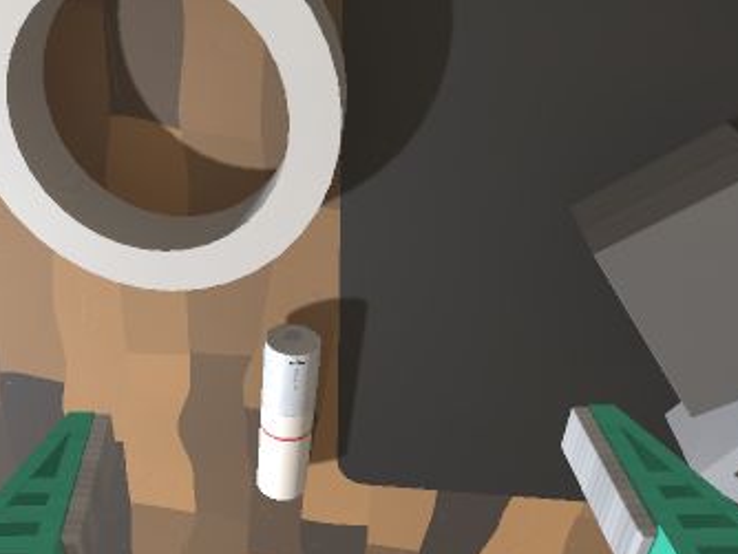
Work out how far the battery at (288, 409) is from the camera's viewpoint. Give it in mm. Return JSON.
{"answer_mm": 240}

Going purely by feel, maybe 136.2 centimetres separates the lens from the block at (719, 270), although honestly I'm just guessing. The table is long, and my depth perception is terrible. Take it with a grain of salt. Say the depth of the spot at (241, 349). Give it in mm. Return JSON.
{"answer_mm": 251}

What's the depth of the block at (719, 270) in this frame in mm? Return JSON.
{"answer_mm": 197}

